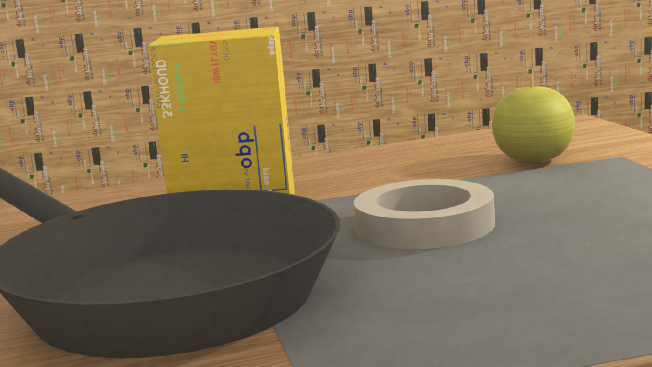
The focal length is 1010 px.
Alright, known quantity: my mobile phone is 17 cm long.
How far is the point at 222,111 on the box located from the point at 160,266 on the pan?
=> 13.8 cm.
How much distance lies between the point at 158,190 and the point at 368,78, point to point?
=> 296.8 cm.
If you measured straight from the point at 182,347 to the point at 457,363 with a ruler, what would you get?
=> 16.6 cm.
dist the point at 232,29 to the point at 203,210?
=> 310.1 cm.
